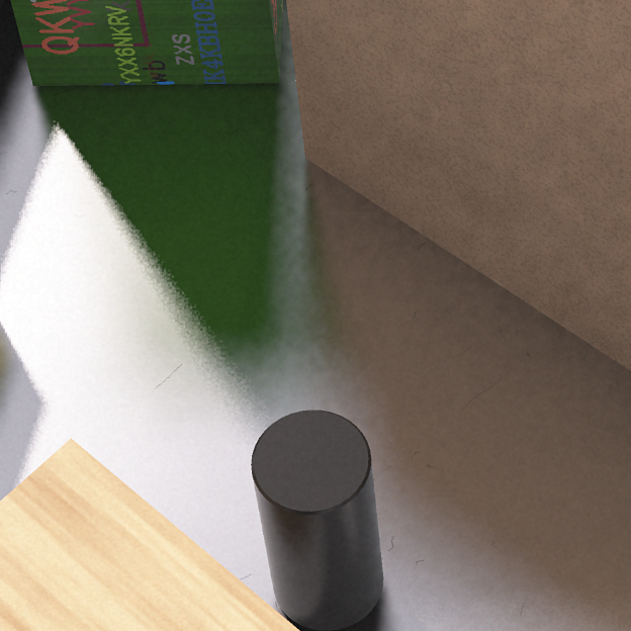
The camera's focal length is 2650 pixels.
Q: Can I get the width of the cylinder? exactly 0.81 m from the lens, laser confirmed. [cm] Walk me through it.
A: Depth ≈ 81.0 cm, as given
Edge pixels: (262, 527), (376, 513)
Apparent span = √((376 − 262)² + (527 − 513)²) = 115 px
Actual span = depth × apparent span / focal length = 81.0 × 115 / 2650 = 3.5 cm
